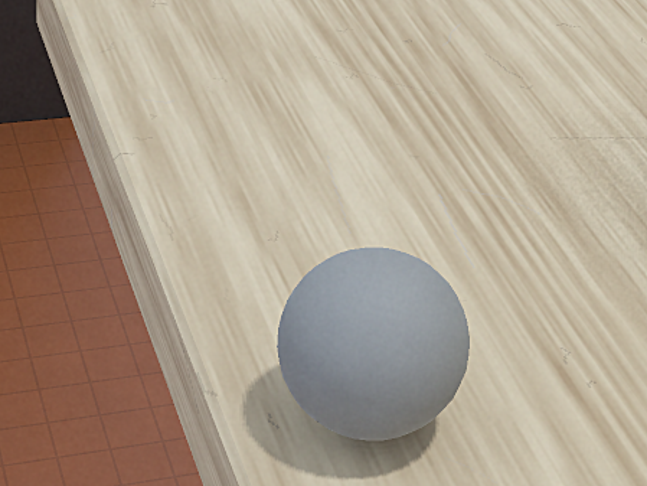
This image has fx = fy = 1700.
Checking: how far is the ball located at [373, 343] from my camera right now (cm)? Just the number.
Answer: 35.8
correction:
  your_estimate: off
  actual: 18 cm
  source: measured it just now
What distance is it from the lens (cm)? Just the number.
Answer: 18
